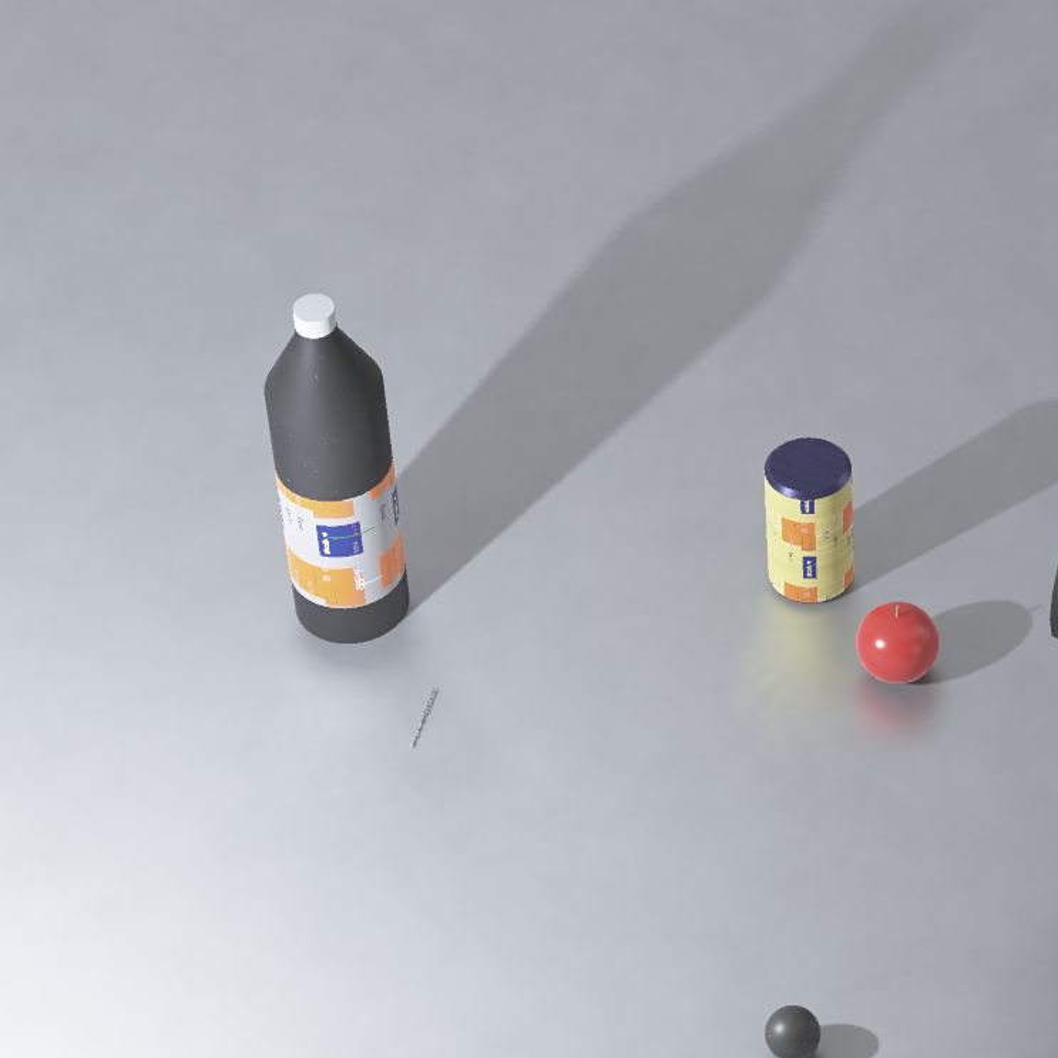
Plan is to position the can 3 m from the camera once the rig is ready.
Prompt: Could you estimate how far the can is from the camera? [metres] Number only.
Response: 3.75

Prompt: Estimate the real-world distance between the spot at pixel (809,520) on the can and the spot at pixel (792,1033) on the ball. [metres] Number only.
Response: 0.45

